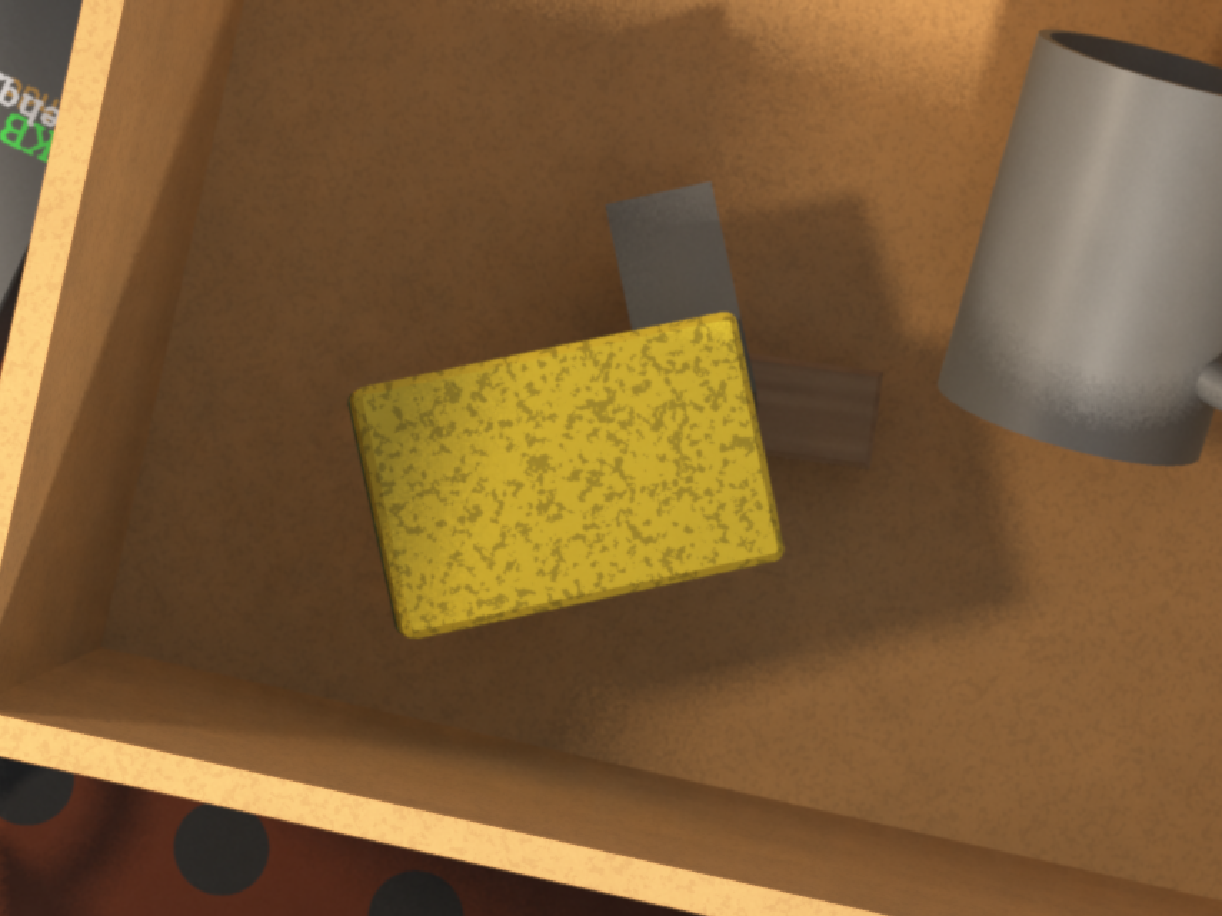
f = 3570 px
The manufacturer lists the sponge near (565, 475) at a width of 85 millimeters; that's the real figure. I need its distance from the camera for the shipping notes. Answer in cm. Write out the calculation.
True size = 8.5 cm (from the question)
Edges: (540, 351), (592, 600)
Size in the image = sqrt((592 - 540)^2 + (600 - 351)^2) = 254 px
Distance from the camera = focal length * true size / size in the image = 3570 * 8.5 / 254 = 119.5 cm
